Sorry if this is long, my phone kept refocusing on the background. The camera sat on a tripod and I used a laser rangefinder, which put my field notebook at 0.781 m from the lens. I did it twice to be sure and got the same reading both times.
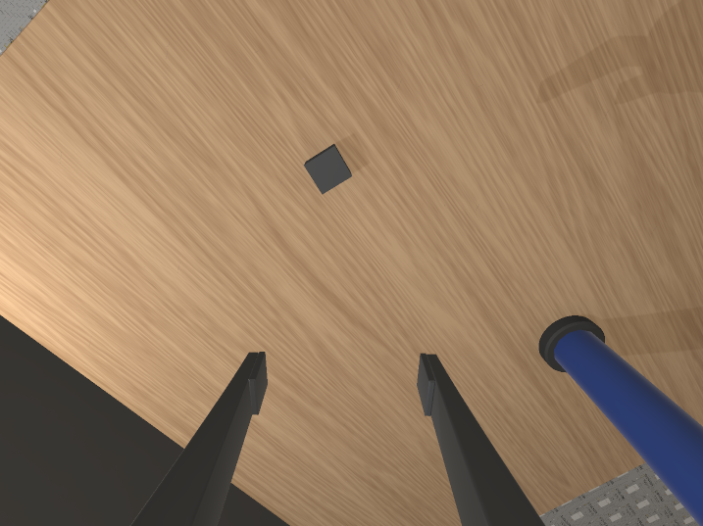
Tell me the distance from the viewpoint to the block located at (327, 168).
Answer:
around 0.402 m
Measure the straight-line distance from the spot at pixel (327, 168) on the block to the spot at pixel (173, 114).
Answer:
around 0.185 m
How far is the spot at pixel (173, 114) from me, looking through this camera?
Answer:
around 0.407 m
